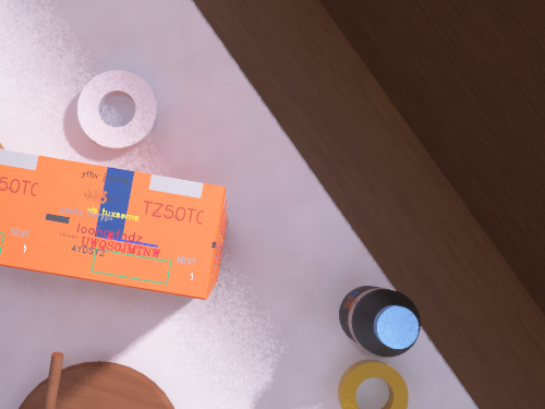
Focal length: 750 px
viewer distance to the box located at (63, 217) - 362 mm
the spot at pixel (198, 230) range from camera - 365 mm
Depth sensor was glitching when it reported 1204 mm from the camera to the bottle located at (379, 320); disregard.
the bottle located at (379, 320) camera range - 539 mm
